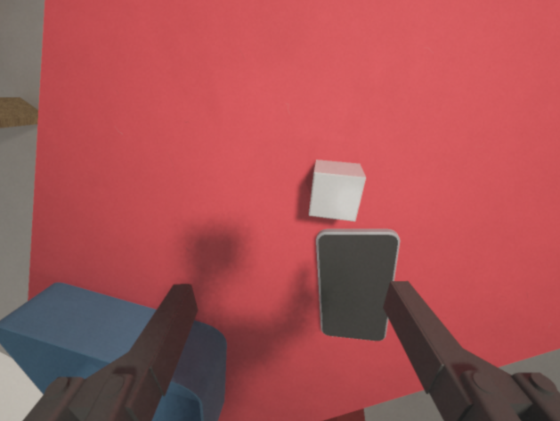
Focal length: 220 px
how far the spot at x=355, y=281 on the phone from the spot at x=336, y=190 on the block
0.118 m
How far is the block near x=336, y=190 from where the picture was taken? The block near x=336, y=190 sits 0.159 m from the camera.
0.159 m
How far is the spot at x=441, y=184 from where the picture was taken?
0.177 m
